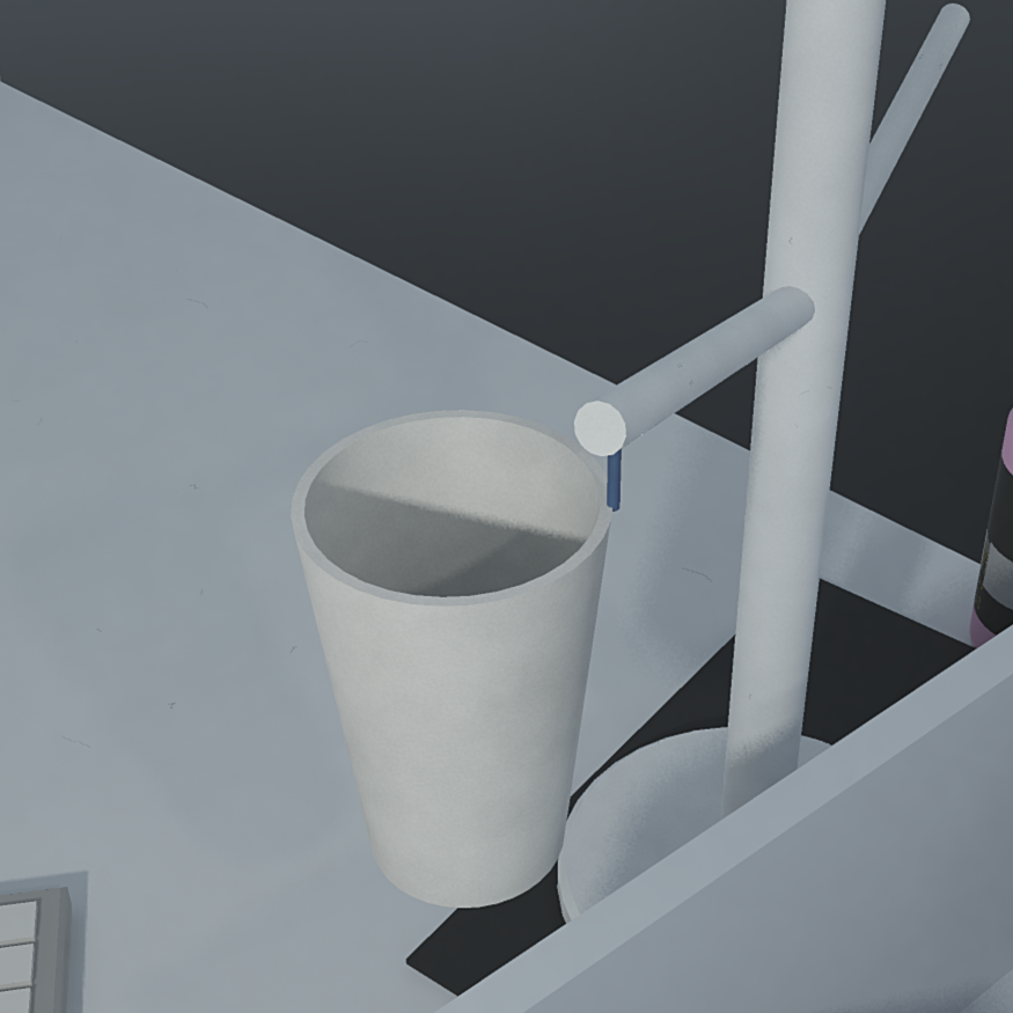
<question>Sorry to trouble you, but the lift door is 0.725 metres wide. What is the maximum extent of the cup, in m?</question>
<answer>0.125 metres</answer>
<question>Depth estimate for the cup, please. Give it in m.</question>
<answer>0.409 metres</answer>
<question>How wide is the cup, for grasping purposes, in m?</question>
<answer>0.064 metres</answer>
